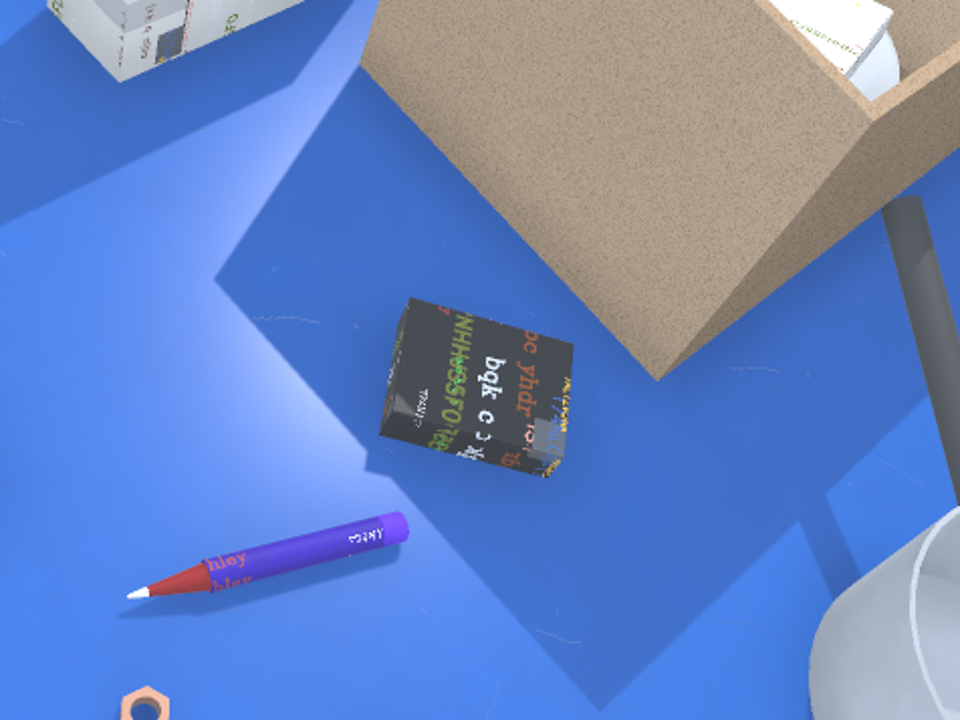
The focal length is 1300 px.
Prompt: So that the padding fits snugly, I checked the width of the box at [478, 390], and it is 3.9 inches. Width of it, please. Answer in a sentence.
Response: The stated value is 3.9 inches.

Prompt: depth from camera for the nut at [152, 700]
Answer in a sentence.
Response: The depth is 22.9 inches.

